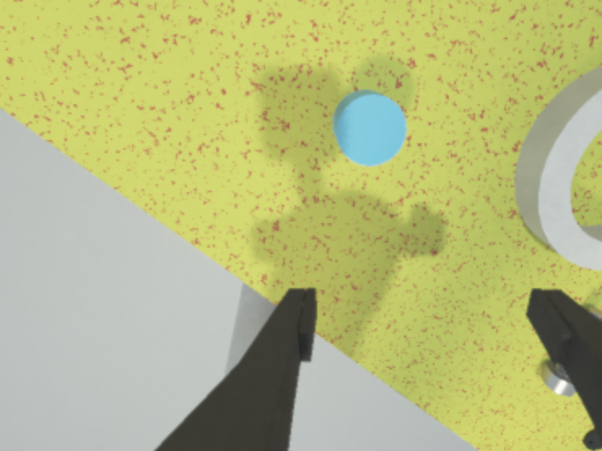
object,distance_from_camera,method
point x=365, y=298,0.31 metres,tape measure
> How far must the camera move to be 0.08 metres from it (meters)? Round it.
0.23
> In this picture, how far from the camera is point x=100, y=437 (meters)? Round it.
1.57
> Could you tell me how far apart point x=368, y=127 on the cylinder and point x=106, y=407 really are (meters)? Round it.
1.63
